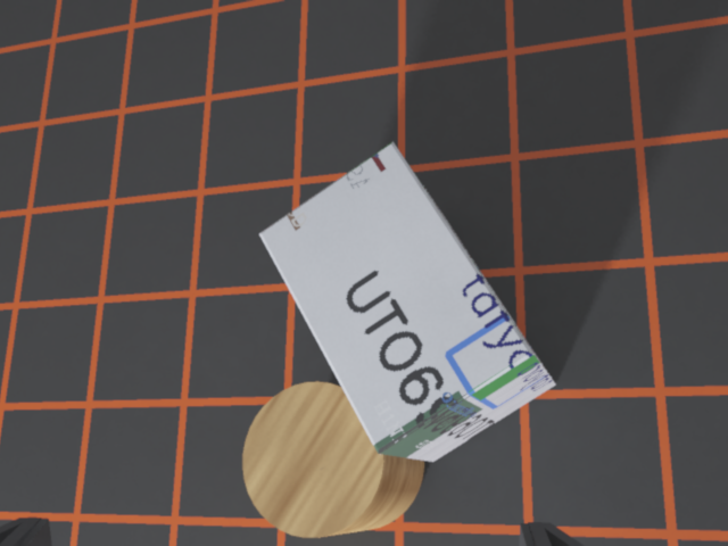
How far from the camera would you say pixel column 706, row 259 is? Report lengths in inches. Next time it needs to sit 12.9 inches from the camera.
9.5 inches

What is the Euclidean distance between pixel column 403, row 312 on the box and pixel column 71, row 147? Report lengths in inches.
8 inches

